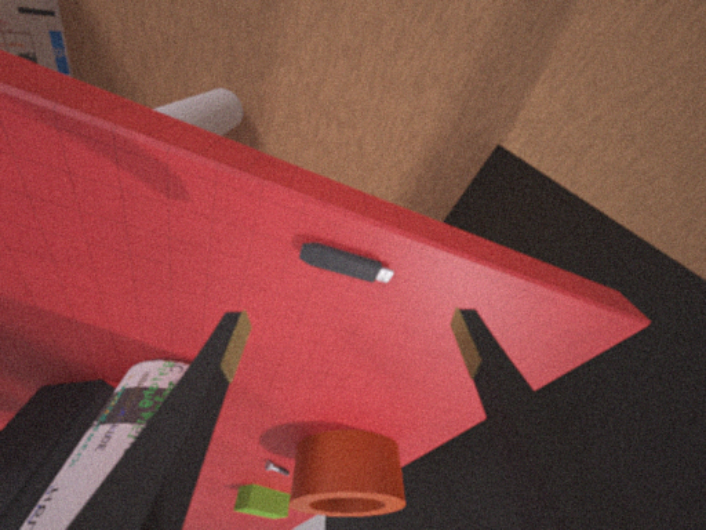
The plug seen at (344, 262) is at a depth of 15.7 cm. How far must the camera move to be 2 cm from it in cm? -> 13.7
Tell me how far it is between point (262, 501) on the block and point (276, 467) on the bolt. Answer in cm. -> 16.2
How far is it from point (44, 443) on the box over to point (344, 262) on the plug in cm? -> 28.6
